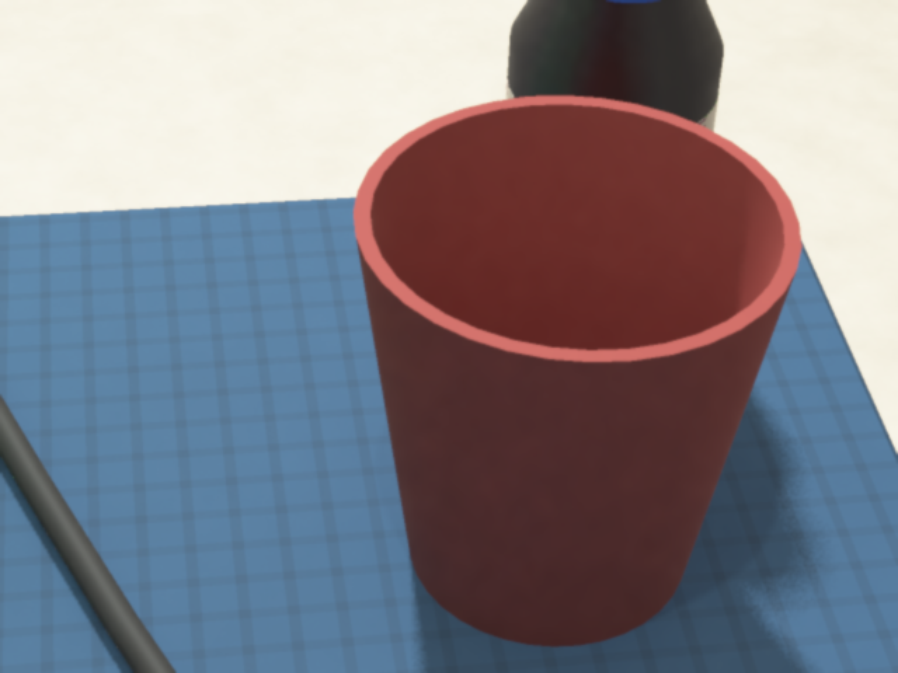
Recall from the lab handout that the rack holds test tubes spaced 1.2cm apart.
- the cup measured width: 7.2cm
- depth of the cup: 37.4cm
